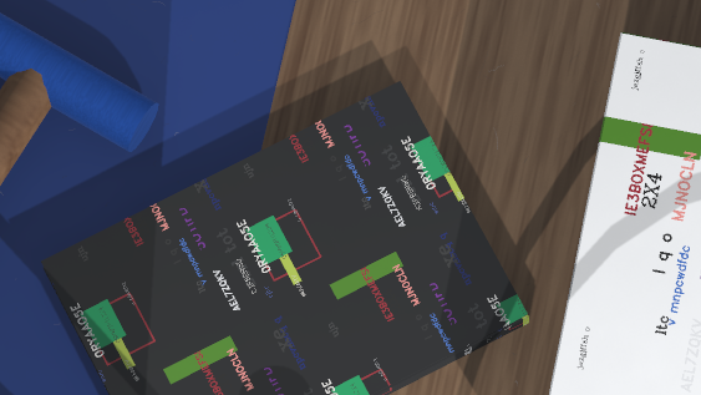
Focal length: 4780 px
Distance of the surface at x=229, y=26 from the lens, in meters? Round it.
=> Roughly 2.3 m
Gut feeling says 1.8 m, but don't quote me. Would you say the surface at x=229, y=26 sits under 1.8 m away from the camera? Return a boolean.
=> False
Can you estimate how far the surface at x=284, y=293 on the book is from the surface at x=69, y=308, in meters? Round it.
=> Roughly 0.1 m
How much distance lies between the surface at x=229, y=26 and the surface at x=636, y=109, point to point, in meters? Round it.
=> Roughly 0.2 m
